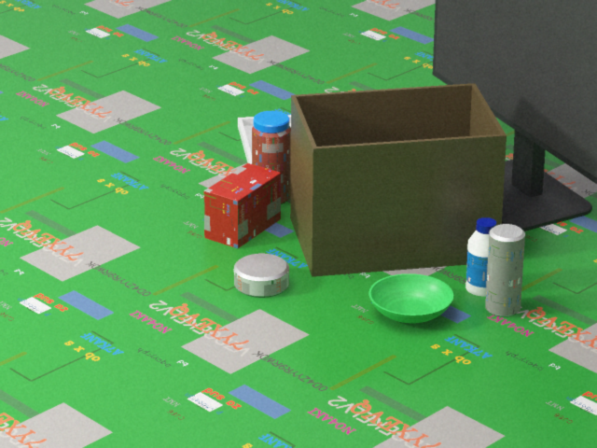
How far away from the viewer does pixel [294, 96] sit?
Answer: The camera sees pixel [294, 96] at a depth of 3.44 m.
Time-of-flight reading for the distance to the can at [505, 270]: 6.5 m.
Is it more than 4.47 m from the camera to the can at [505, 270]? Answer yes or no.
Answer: Yes.
